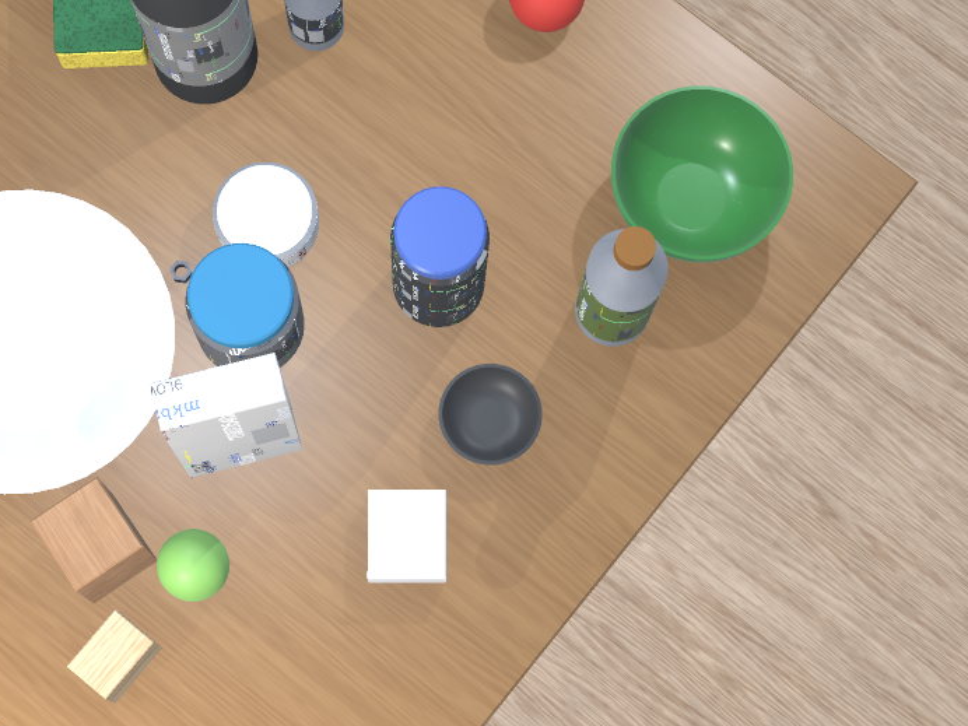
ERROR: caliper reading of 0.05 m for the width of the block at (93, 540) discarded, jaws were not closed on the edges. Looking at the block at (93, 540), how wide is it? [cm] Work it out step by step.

Distance ≈ 145.2 cm
Edges: (59, 563), (128, 517)
Size in pixels = sqrt((128 - 59)^2 + (563 - 517)^2) = 83 px
Focal length ≈ 1920 px
Actual size = distance * size in pixels / focal length = 145.2 * 83 / 1920 = 6.3 cm
